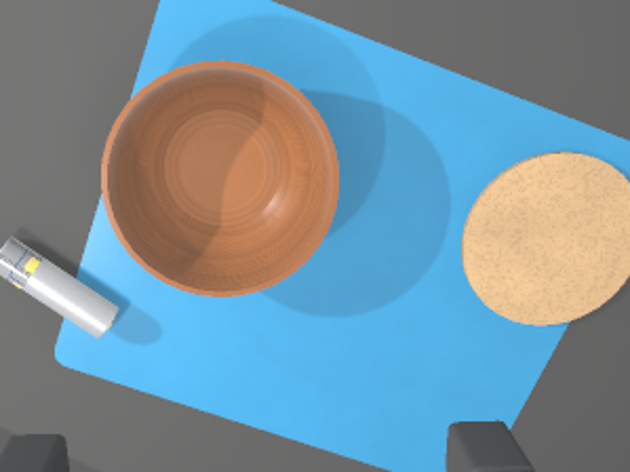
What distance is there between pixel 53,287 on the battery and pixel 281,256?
~12.3 centimeters
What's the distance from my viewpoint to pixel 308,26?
Somewhere near 40.4 centimeters.
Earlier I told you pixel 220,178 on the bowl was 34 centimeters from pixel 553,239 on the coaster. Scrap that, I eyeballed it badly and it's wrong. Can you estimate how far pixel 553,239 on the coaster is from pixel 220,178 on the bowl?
roughly 18.4 centimeters
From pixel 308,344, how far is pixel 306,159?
Close to 11.2 centimeters.
